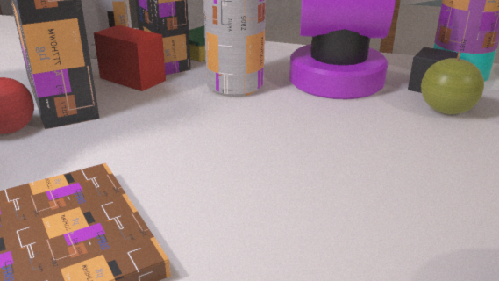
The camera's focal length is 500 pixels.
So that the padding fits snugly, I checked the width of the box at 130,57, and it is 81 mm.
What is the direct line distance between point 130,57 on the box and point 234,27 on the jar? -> 128 mm
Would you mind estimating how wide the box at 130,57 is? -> 81 mm wide.
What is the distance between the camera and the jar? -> 512 mm from the camera.
